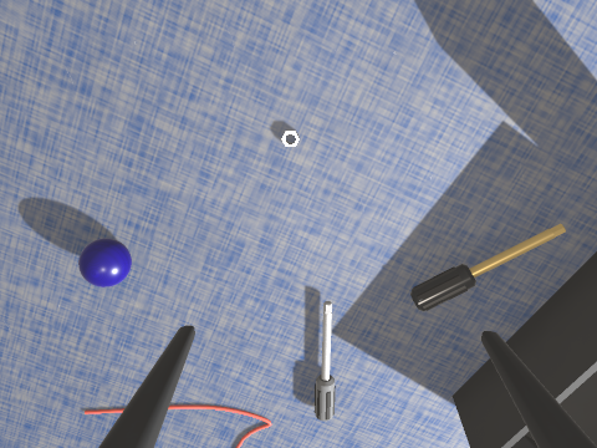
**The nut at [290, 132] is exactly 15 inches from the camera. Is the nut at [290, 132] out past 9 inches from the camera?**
yes

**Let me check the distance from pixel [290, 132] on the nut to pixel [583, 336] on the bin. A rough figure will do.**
Straight line: 11 inches.

